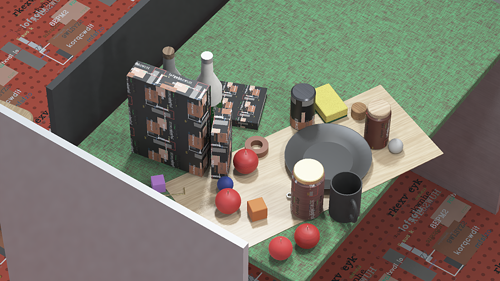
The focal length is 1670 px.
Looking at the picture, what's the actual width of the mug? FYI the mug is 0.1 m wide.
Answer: 0.1 m
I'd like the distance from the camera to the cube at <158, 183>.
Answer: 5.45 m
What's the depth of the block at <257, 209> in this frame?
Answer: 5.37 m
